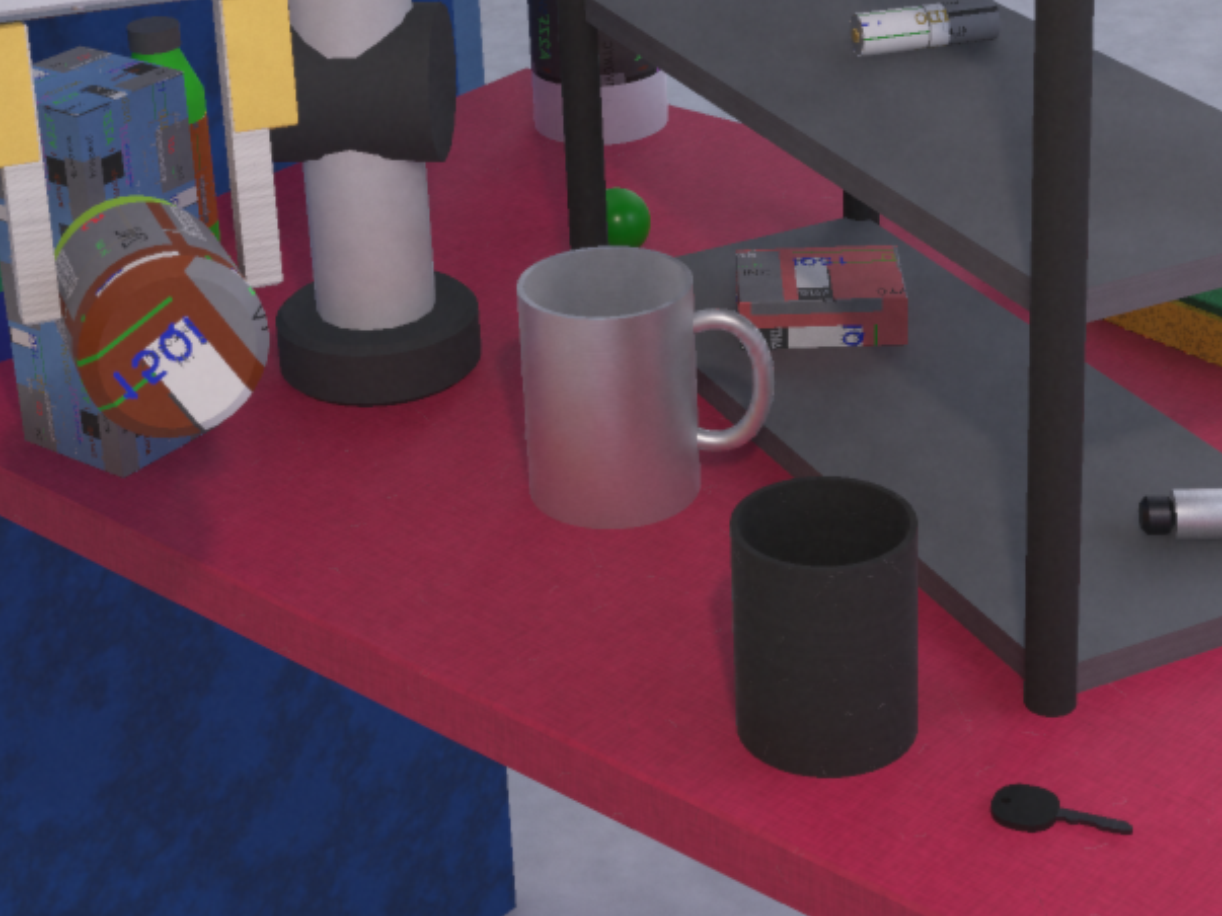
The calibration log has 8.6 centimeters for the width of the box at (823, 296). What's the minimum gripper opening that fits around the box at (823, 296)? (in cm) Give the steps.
Real size = 8.6 cm (your figure)
Answer: 8.6 cm
